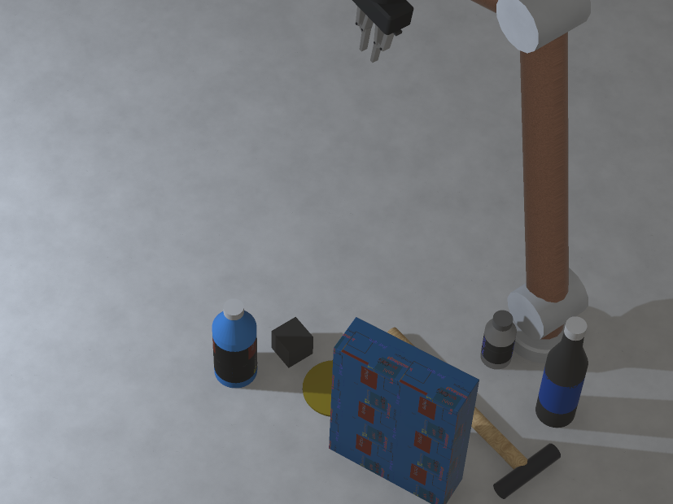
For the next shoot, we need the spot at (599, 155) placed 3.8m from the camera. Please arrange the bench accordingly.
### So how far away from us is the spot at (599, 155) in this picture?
around 2.97m

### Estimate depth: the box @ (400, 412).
around 2.43m

